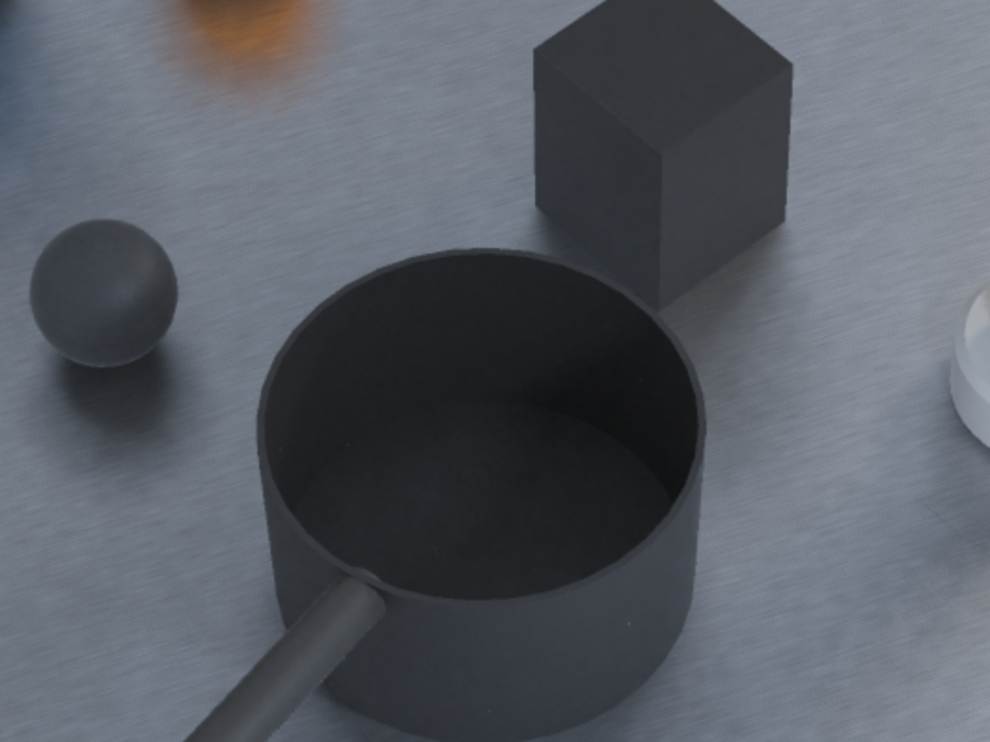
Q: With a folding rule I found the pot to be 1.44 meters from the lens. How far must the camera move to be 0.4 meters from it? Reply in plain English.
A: That comes to 1.04 meters.
